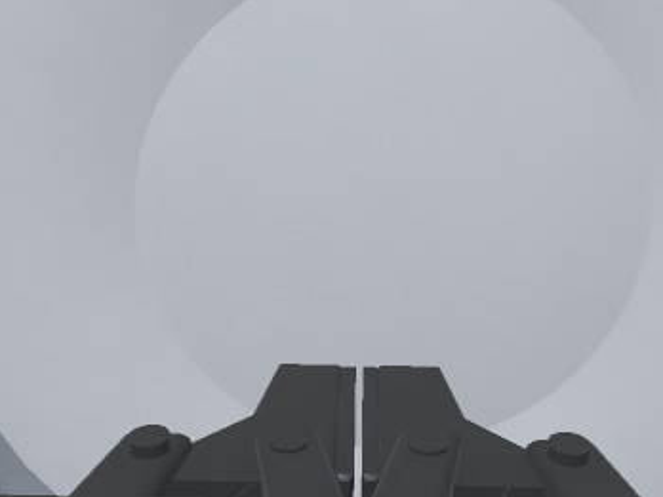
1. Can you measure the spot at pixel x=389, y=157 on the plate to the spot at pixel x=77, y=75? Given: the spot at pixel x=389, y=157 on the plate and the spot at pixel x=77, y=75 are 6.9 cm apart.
6.9 cm.
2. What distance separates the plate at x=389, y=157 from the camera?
19.5 cm.
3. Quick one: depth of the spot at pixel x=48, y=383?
20.4 cm.
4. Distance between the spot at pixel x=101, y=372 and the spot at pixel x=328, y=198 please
6.7 cm.
